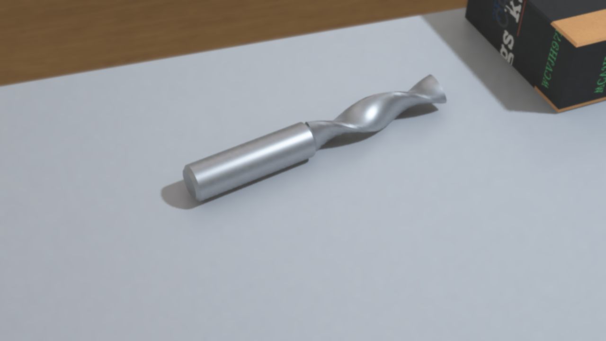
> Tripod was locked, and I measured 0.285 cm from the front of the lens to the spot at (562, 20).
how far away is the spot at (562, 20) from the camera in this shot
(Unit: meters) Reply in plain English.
0.285 cm can't be right. It looks like about 0.285 m.
